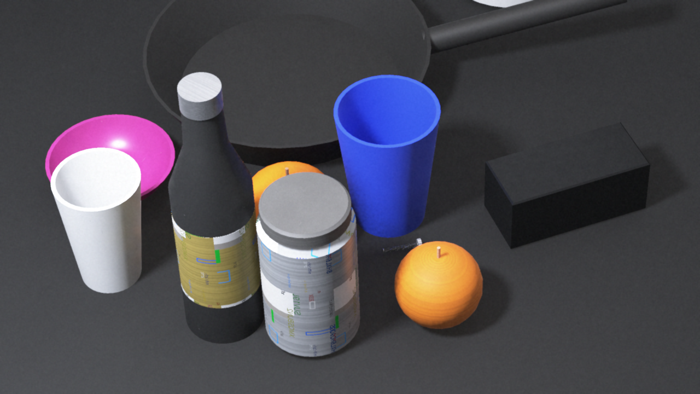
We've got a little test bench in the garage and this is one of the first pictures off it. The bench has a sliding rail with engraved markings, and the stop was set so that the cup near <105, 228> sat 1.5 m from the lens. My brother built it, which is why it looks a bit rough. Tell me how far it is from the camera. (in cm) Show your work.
Distance ≈ 150.0 cm (as stated)
No estimate is needed, so the answer is 150.0 cm.
